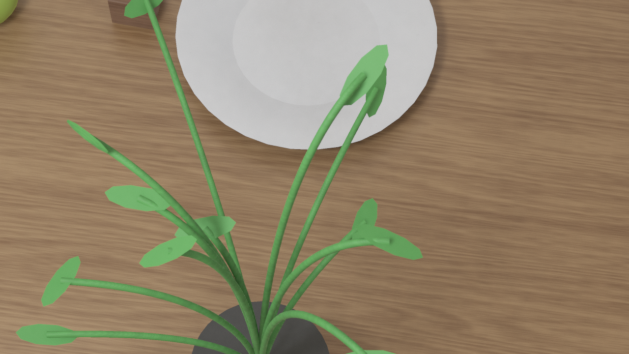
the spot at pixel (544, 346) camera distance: 929 mm.
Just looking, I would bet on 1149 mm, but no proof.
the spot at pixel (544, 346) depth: 929 mm.
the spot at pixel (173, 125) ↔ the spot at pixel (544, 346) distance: 323 mm.
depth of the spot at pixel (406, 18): 1026 mm.
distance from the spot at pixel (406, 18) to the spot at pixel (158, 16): 197 mm.
